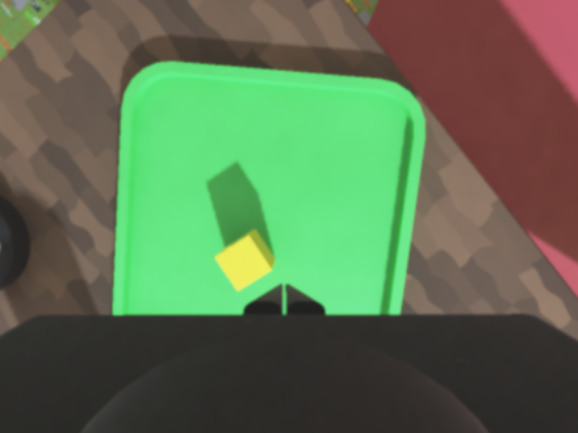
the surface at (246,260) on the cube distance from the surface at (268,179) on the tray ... 2.6 in
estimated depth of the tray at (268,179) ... 10.4 in
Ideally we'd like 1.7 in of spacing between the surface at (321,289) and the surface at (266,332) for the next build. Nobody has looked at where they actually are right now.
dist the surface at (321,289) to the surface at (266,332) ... 7.5 in
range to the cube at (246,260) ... 9.6 in
